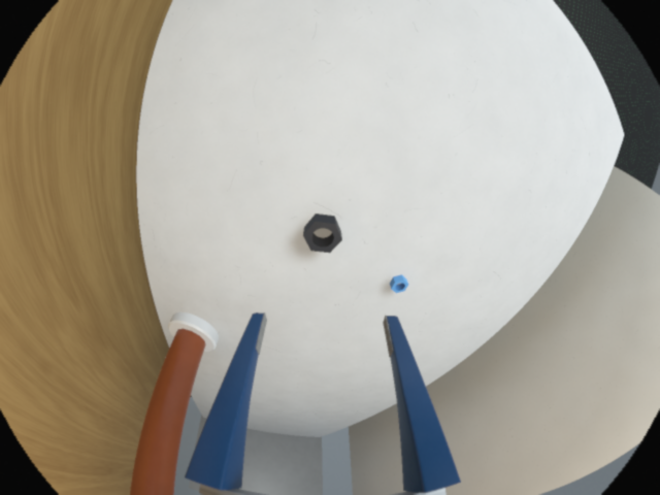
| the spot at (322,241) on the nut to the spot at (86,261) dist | 450 mm |
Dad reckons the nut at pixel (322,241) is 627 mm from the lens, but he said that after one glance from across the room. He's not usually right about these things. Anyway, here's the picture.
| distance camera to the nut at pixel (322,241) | 223 mm |
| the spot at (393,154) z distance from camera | 182 mm |
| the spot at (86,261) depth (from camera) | 250 mm |
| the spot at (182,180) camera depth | 186 mm |
